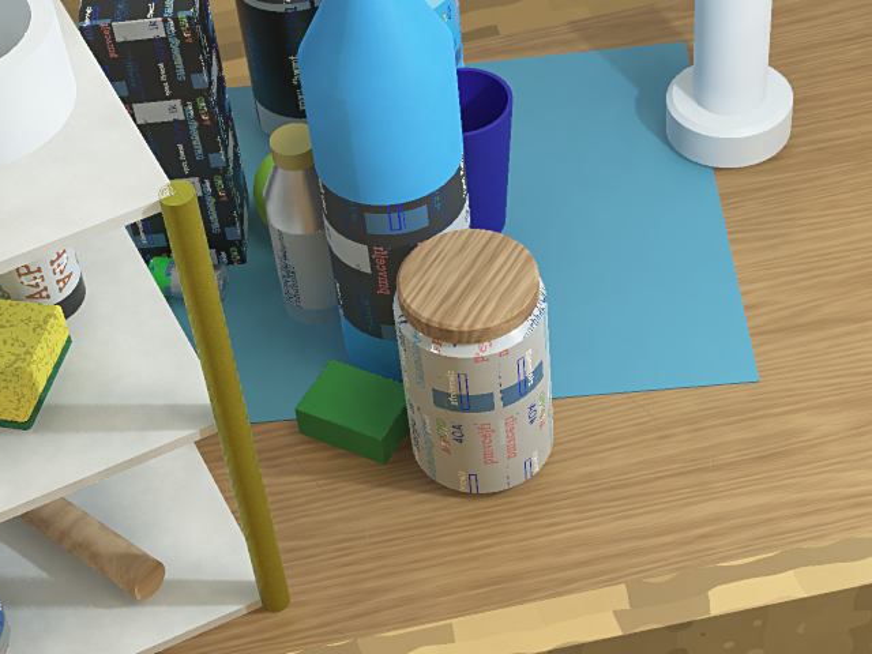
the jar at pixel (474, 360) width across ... 0.08 meters
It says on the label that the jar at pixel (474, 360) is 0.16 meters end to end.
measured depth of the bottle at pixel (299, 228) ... 1.16 meters
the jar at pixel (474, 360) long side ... 0.16 meters
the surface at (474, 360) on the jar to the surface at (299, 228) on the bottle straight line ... 0.19 meters
